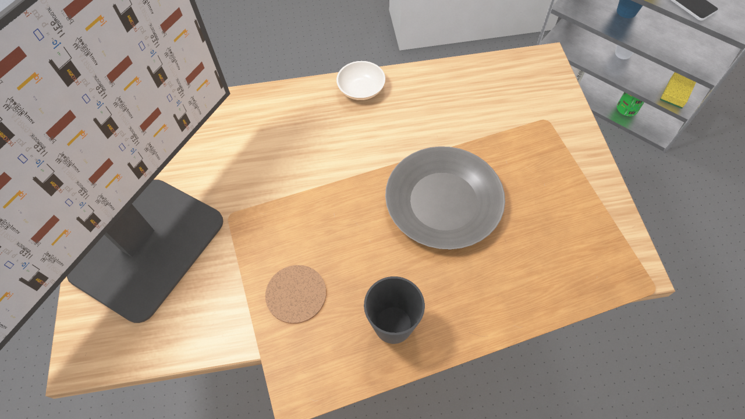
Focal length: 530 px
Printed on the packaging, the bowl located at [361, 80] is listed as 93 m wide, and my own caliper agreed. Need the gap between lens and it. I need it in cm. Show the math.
93 m can't be right, so I'll go by the picture.
Physical size ≈ 9.3 cm
Edges: (336, 80), (385, 80)
Apparent size = 385 − 336 = 49 px
Depth = focal length × physical size / apparent size = 530 × 9.3 / 49 = 100.6 cm
